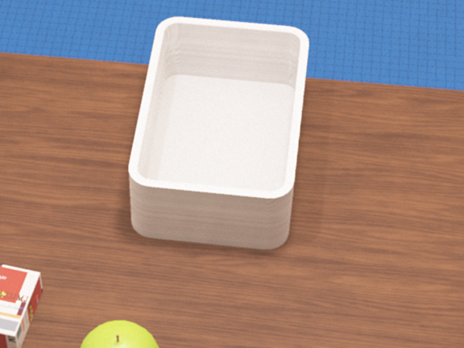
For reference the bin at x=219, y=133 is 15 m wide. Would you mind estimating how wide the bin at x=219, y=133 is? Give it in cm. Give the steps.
15 m can't be right, so I'll go by the picture.
Depth ≈ 127.8 cm
Edges: (137, 123), (298, 140)
Apparent size = √((298 − 137)² + (140 − 123)²) = 162 px
Focal length ≈ 1390 px
Actual size = depth × apparent size / focal length = 127.8 × 162 / 1390 = 14.9 cm
